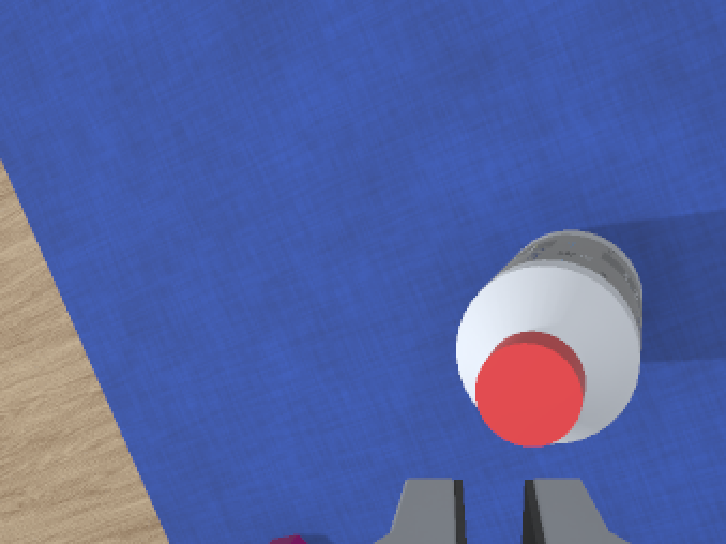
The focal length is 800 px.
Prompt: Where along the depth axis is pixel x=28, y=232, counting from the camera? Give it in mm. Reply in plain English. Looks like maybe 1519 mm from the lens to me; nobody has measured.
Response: 1612 mm.

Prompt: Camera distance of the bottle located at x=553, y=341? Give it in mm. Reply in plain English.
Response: Around 222 mm.

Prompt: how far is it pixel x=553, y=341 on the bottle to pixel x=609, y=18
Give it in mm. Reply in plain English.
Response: Roughly 157 mm in a straight line.

